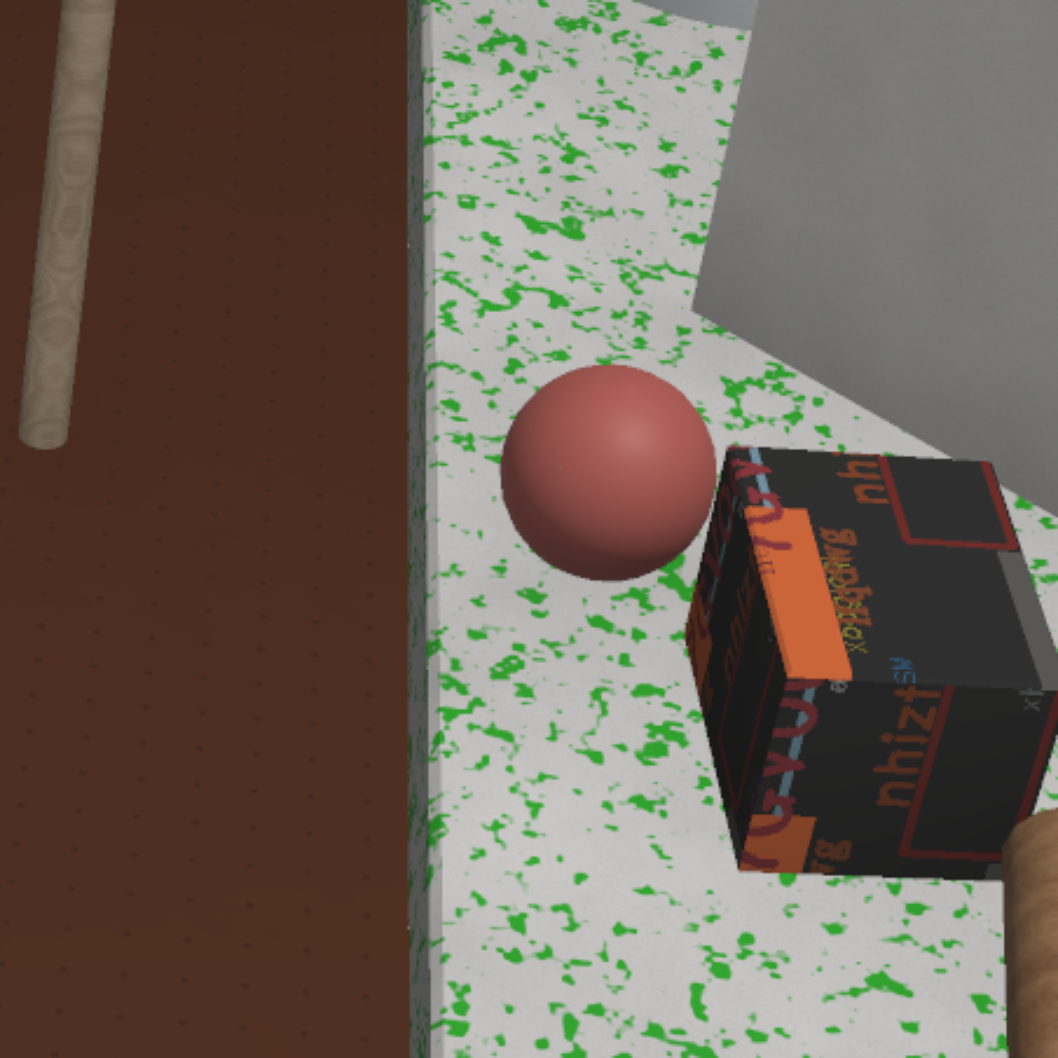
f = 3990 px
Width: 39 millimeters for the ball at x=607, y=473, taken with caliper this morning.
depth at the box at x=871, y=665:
668 millimeters
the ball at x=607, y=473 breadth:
39 millimeters
